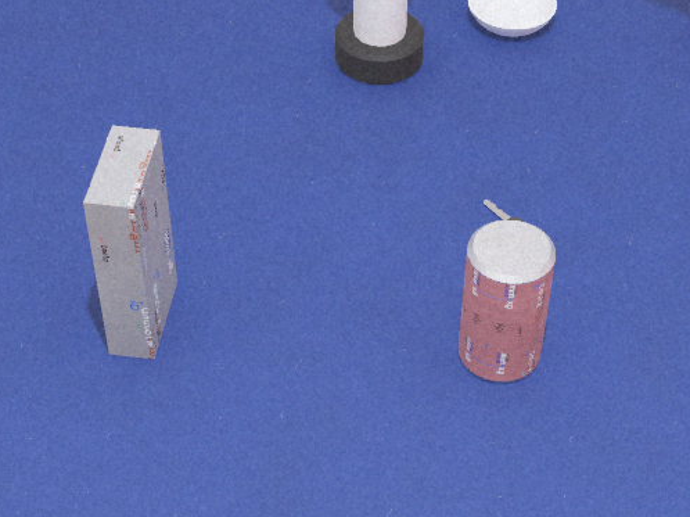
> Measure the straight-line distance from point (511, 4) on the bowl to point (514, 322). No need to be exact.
approx. 0.5 m
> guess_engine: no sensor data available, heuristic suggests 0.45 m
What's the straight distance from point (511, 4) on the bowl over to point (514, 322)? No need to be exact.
approx. 0.5 m
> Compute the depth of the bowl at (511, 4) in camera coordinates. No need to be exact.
approx. 1.51 m
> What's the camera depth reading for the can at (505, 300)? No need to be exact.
approx. 1.11 m
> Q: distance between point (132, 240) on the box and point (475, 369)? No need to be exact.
approx. 0.29 m
